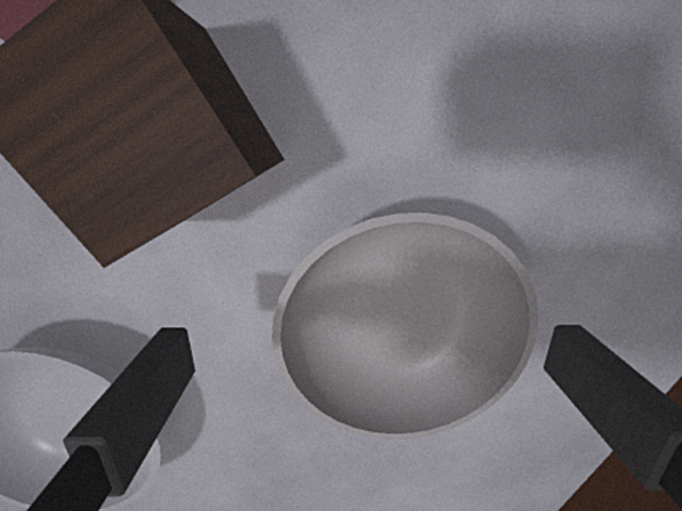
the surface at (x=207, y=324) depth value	14.3 centimetres.
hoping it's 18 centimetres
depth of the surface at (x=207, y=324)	14.3 centimetres.
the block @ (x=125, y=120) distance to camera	7.1 centimetres.
